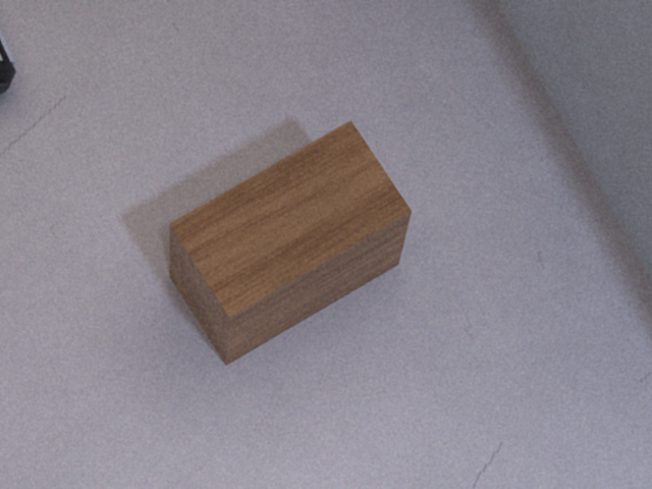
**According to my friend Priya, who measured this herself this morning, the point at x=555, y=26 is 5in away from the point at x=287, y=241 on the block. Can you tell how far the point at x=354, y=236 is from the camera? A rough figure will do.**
about 37in

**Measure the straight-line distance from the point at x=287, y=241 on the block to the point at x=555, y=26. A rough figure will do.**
5in

